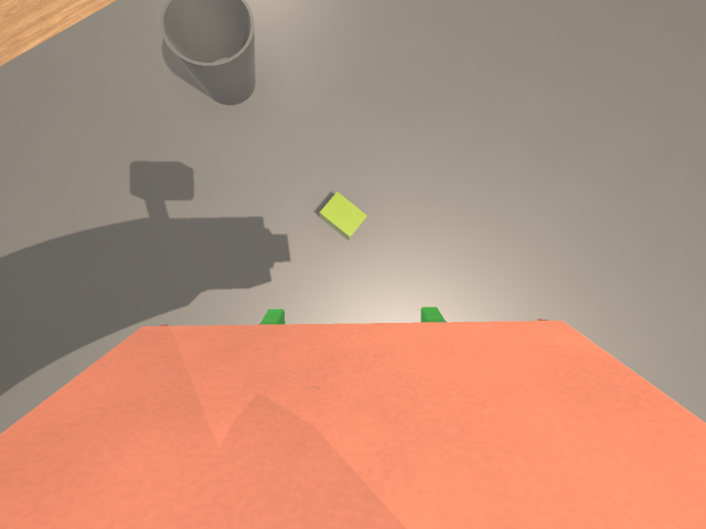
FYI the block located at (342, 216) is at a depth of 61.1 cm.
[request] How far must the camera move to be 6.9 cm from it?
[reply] 54.2 cm
